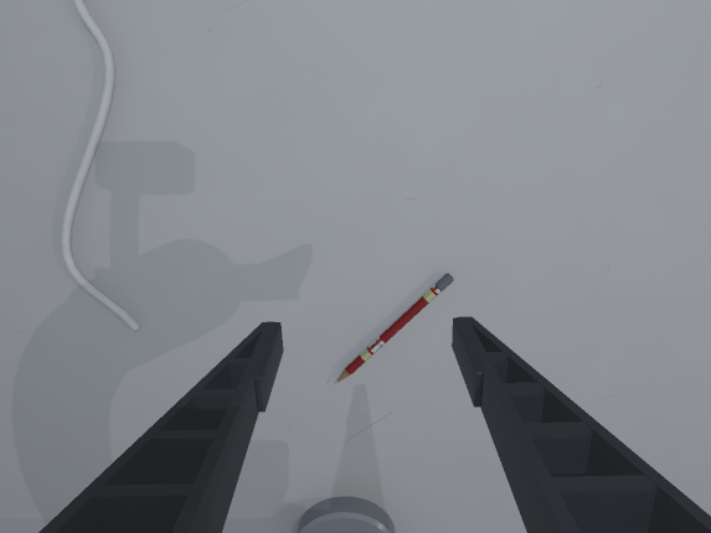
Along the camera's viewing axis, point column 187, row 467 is 98 mm out.
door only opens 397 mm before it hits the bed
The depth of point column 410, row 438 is 402 mm.
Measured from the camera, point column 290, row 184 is 331 mm away.
